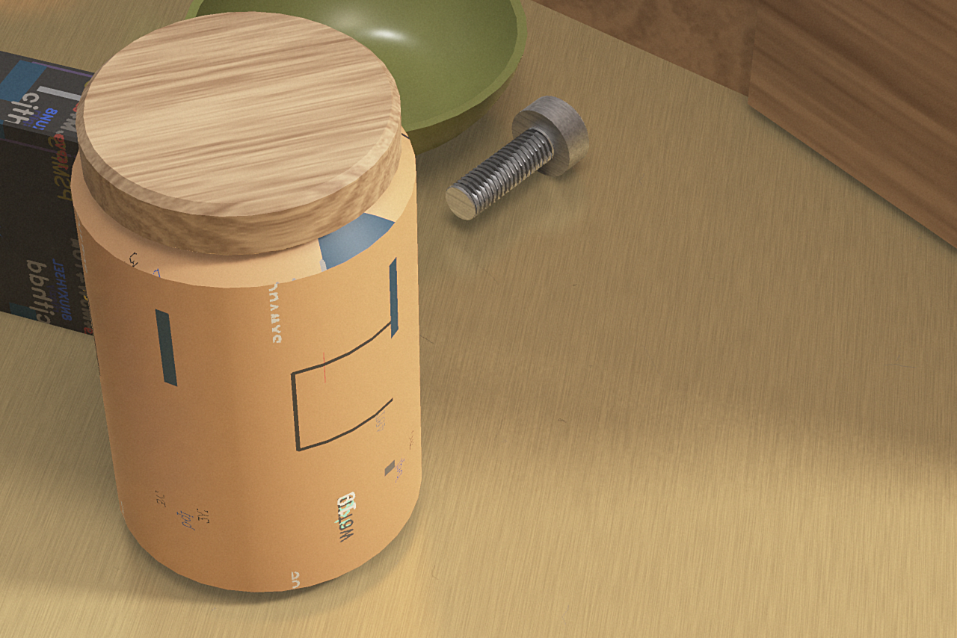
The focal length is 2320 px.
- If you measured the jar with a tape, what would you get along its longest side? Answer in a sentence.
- My estimate is 144 mm.
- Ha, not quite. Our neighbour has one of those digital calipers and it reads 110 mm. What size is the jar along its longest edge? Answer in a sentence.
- It's 110 mm long.
